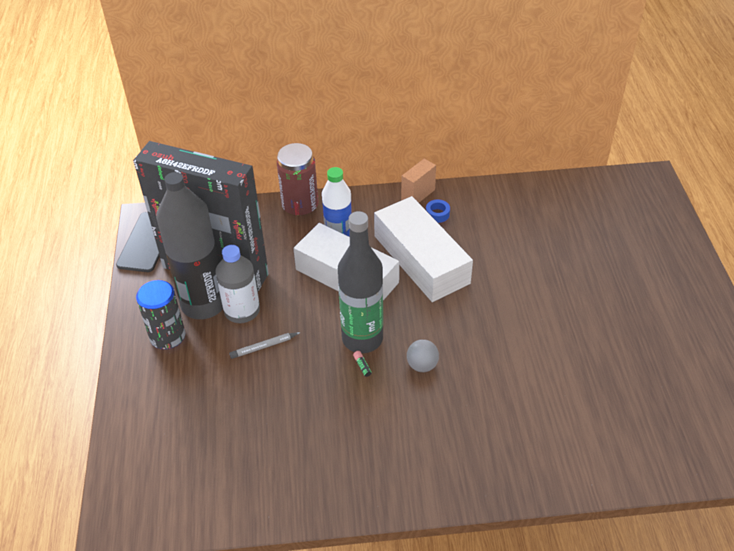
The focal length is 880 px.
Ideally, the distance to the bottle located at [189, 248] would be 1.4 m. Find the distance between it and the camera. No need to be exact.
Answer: The bottle located at [189, 248] sits about 1.5 m away.
